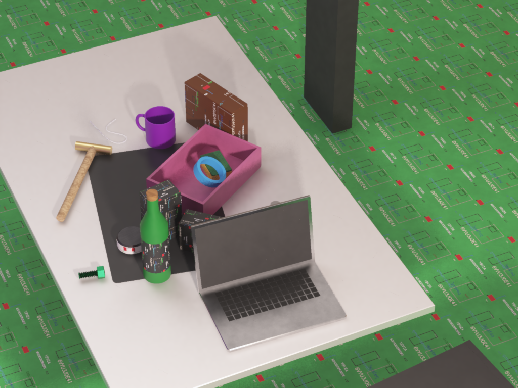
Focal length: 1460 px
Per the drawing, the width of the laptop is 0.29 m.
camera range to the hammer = 3.68 m
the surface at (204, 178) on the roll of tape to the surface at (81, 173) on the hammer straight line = 0.32 m
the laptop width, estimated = 0.29 m
